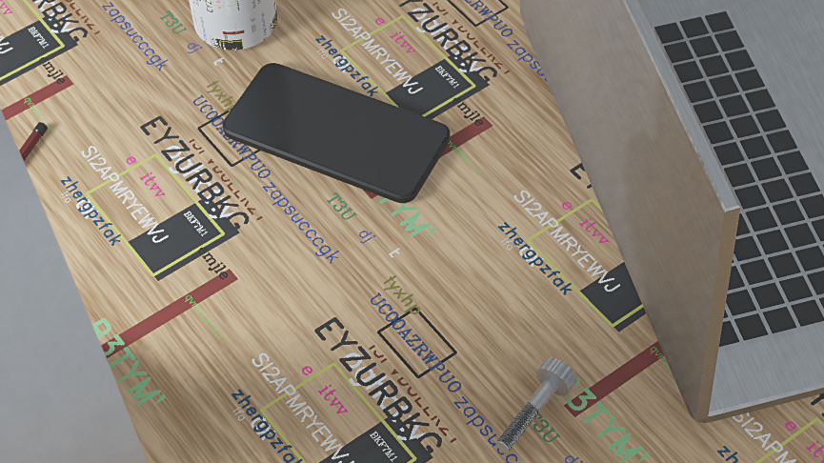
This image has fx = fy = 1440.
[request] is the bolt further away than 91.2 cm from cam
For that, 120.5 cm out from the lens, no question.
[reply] Yes
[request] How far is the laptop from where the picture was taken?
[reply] About 131.5 cm
